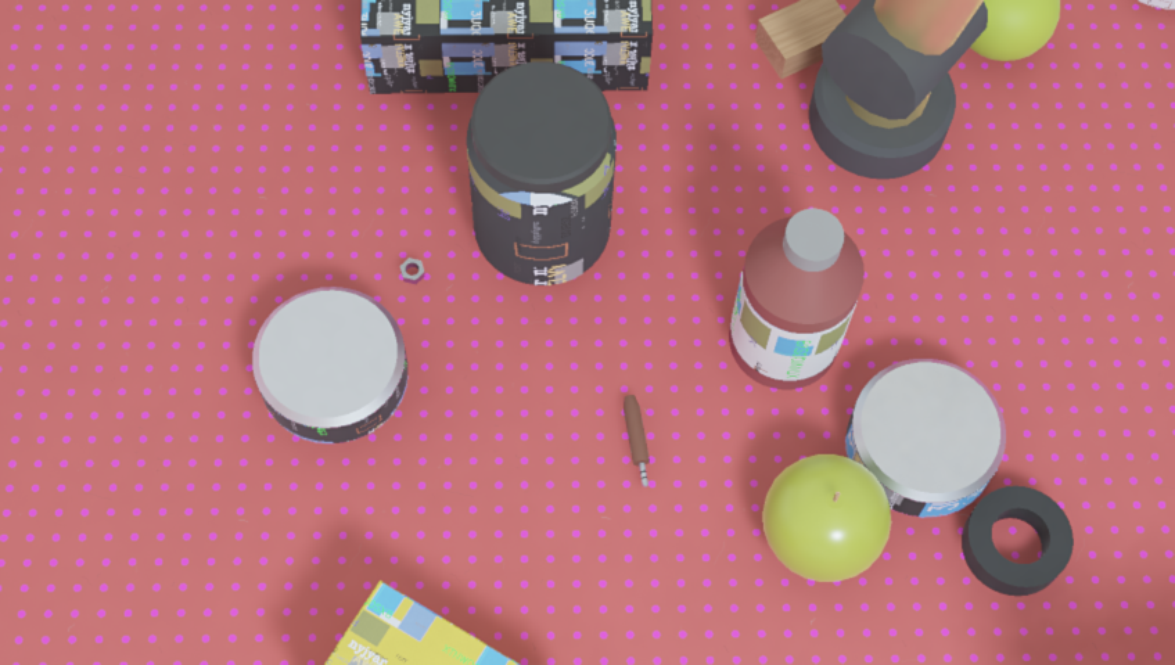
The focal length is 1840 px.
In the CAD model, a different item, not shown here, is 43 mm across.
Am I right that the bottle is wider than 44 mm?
yep
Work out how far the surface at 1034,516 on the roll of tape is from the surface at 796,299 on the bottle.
189 mm
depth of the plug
1034 mm
